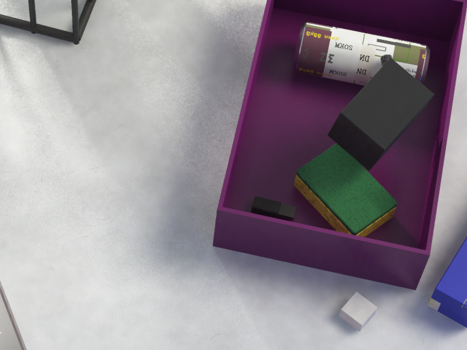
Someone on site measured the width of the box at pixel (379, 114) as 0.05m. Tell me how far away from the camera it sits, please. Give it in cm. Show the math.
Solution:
Actual size = 5.0 cm (as stated)
Edge pixels: (357, 94), (402, 134)
Apparent size = √((402 - 357)² + (134 - 94)²) = 60 px
Focal length ≈ 1460 px
Distance from the camera = focal length · actual size / apparent size = 1460 · 5.0 / 60 = 121.7 cm
